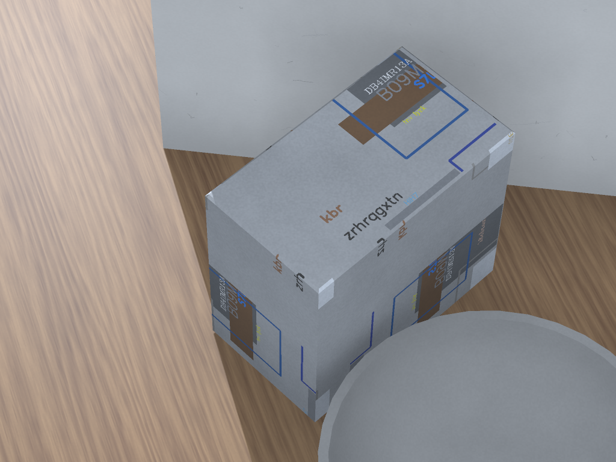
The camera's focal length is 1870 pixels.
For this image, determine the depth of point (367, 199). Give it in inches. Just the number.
21
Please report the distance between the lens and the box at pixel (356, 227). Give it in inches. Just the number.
20.8
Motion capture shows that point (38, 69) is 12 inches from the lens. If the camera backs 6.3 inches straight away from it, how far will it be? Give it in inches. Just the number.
18.3
